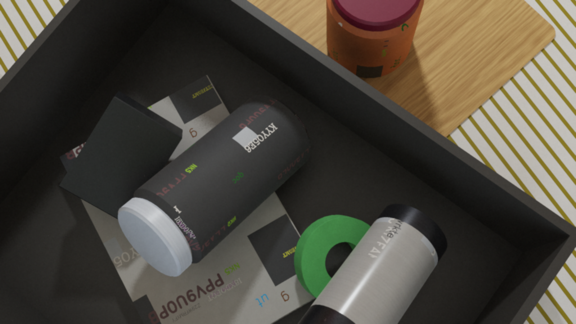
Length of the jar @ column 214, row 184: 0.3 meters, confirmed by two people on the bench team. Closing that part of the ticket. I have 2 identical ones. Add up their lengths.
0.6 meters.
